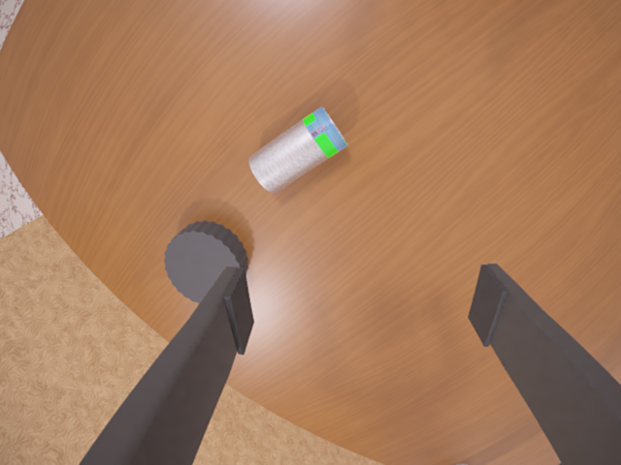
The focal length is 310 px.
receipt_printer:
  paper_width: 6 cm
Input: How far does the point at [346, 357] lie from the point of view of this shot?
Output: The z-distance from the camera to the point at [346, 357] is 24.1 cm.
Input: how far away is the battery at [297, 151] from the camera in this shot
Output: The camera depth at the battery at [297, 151] is 15.3 cm.
